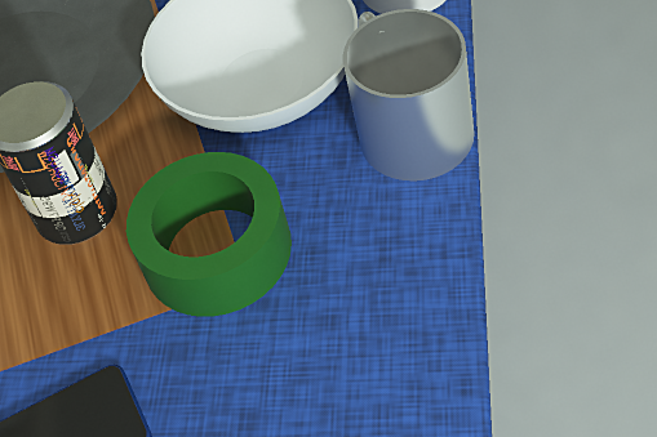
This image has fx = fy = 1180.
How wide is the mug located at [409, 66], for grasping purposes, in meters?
0.087 m
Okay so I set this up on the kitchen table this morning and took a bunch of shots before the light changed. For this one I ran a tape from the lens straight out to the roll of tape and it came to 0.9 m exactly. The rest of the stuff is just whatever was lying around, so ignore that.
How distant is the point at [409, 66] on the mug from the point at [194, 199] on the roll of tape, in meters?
0.2 m
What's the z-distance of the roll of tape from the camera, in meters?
0.9 m
